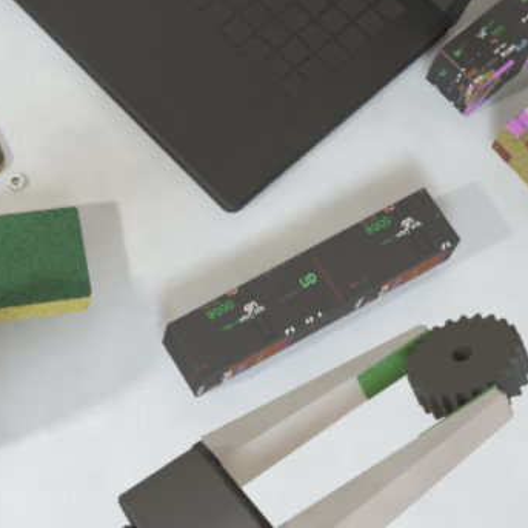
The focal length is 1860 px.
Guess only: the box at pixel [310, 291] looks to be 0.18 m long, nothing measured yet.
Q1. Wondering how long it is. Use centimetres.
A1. 20.2

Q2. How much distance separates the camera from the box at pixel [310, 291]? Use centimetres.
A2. 119

